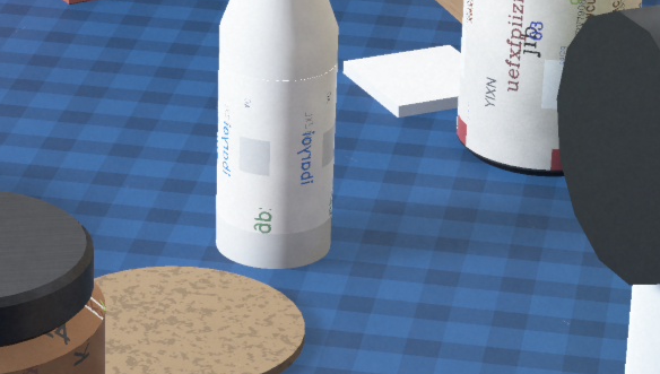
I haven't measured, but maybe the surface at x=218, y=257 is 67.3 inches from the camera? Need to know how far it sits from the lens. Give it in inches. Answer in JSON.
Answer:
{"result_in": 42.6}
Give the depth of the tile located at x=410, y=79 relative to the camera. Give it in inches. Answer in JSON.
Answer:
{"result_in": 48.7}
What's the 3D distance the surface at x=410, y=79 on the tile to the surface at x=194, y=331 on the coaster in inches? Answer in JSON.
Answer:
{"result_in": 10.1}
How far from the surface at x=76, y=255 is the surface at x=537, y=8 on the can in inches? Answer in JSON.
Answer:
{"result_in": 16.1}
